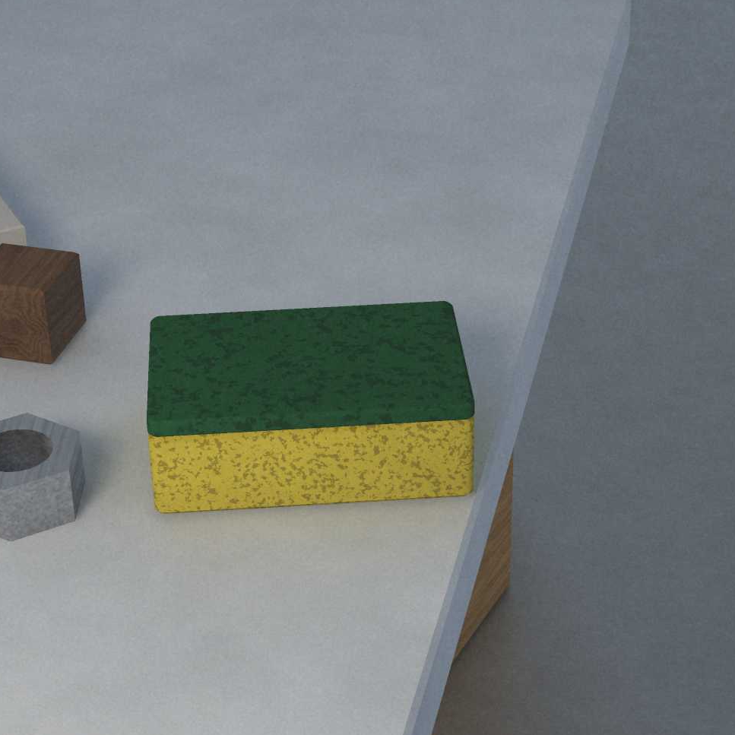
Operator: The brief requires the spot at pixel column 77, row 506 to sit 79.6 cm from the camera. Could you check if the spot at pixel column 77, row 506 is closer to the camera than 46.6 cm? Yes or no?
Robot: no
